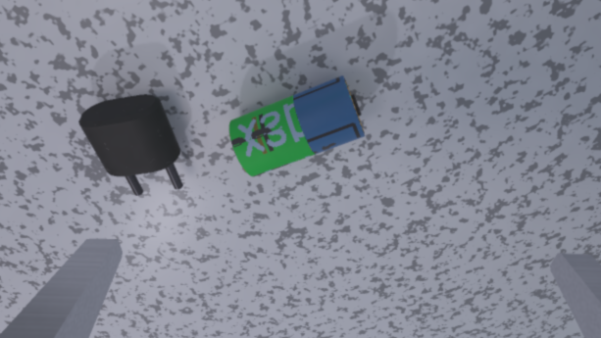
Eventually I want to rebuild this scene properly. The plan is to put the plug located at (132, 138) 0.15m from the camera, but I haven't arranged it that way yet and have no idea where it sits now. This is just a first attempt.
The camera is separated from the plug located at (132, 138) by 0.154m.
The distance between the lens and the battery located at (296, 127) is 0.151m.
